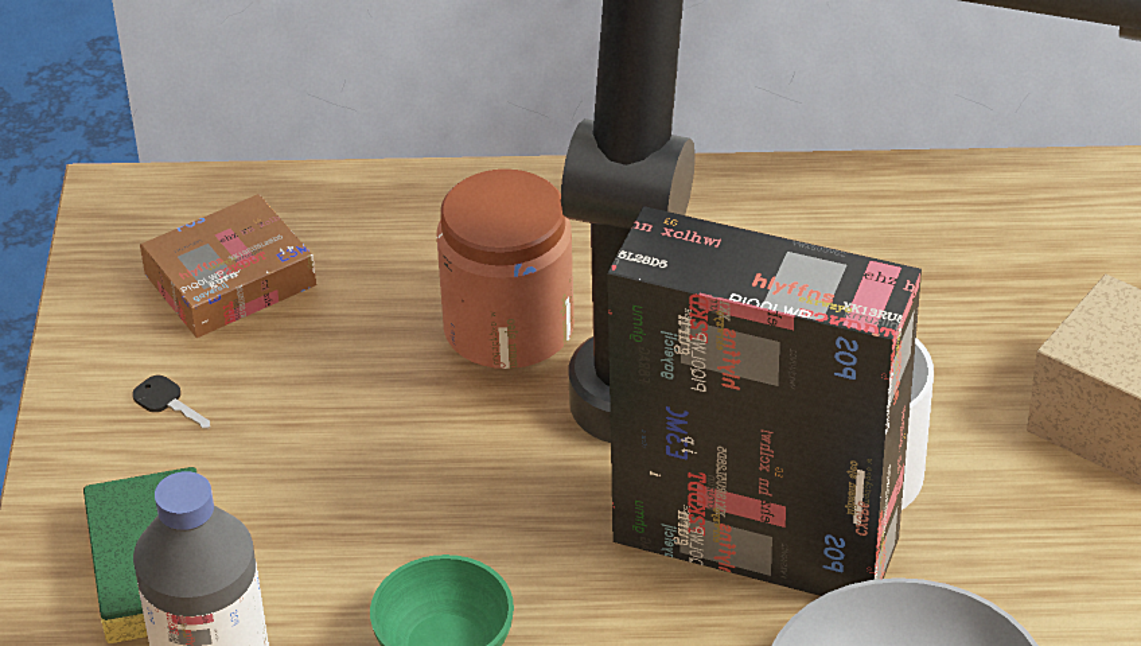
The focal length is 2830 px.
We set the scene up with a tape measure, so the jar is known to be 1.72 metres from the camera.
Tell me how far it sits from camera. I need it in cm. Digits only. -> 172
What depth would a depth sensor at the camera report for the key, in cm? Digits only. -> 176
